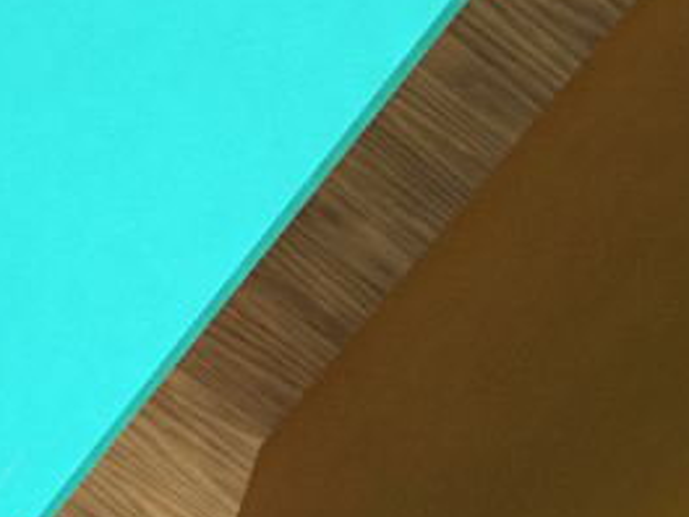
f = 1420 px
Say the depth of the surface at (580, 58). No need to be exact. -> 1.07 meters.
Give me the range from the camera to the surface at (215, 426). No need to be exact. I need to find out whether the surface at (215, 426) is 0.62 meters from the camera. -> 1.19 meters.
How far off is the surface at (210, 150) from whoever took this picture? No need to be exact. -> 0.2 meters.
